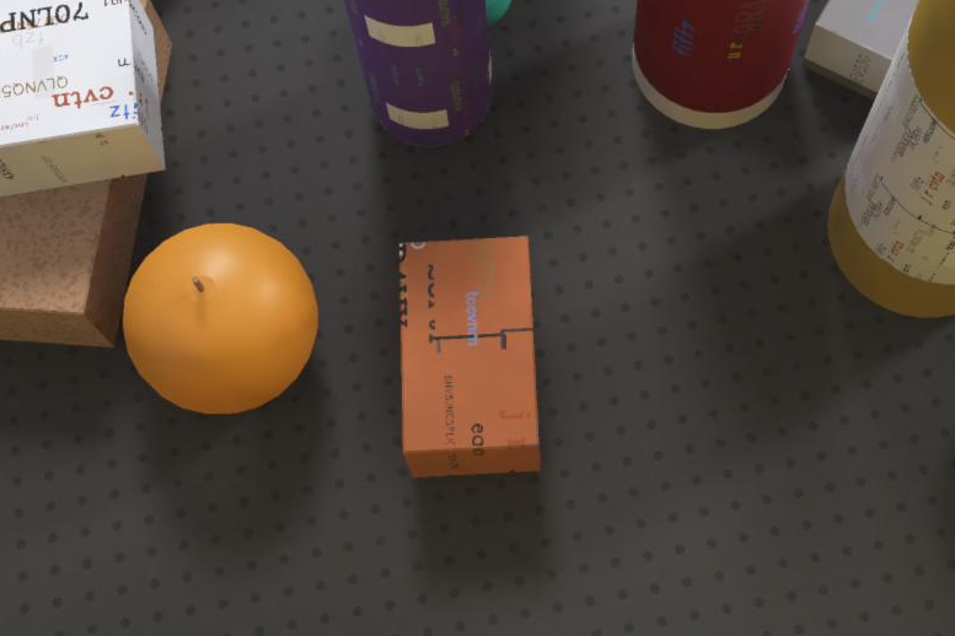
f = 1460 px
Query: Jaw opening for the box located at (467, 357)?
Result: Around 4.9cm, I'd say.
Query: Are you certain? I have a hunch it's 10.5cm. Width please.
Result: Probably around 4.9cm.
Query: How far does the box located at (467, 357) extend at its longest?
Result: Approximately 8.9cm.
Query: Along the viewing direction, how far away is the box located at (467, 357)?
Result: Its depth is about 54.6cm.
